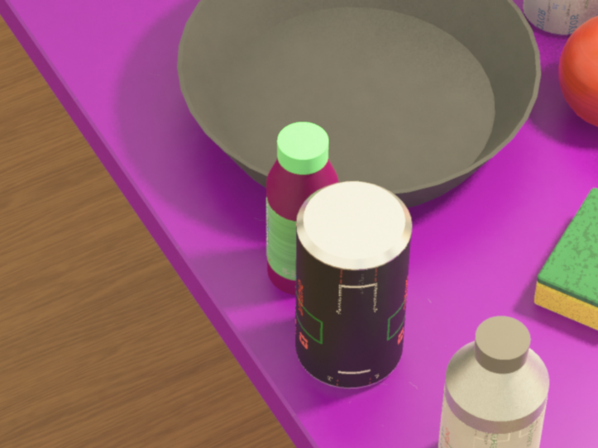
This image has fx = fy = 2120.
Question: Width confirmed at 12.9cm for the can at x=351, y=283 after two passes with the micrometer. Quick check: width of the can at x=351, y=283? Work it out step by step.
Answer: Real span ≈ 12.9 cm (from the question)
So the width is 12.9 cm.
